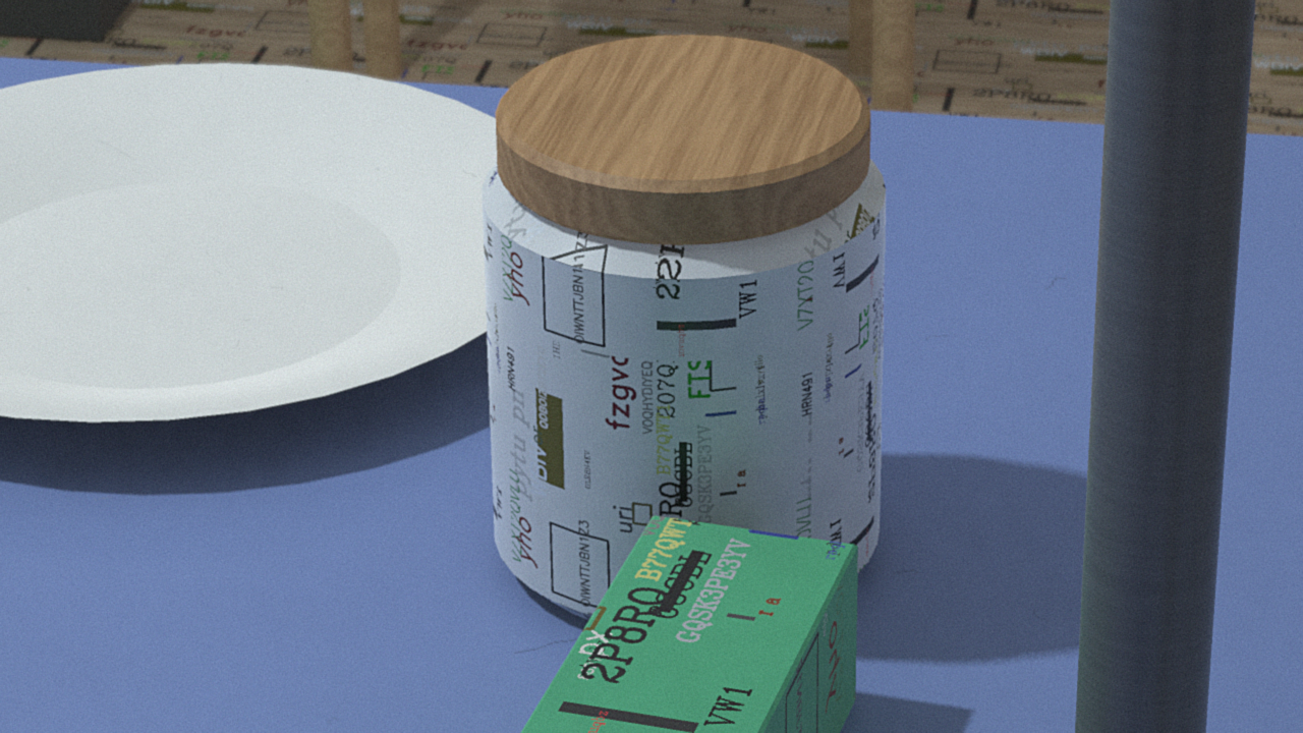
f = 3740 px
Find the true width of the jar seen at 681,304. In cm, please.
8.6 cm
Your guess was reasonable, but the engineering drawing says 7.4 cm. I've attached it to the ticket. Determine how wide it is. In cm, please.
7.4 cm
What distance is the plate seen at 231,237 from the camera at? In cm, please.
85.6 cm
